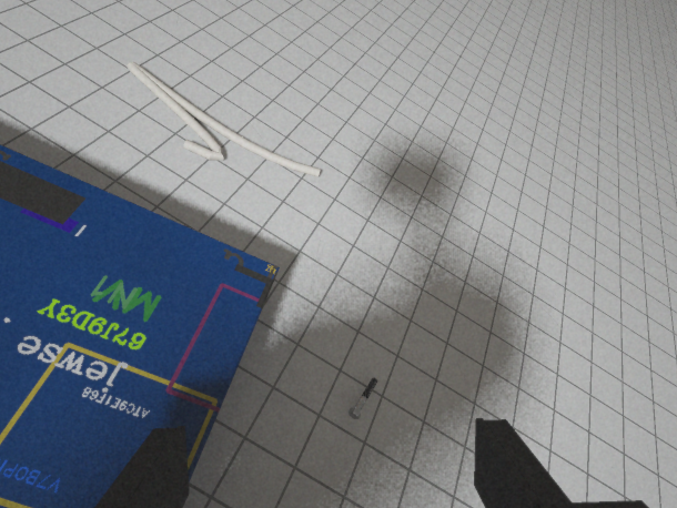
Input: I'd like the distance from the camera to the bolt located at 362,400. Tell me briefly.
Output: The z-distance from the camera to the bolt located at 362,400 is 0.186 m.
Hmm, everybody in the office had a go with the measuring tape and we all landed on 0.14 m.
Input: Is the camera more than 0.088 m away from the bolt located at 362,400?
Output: yes
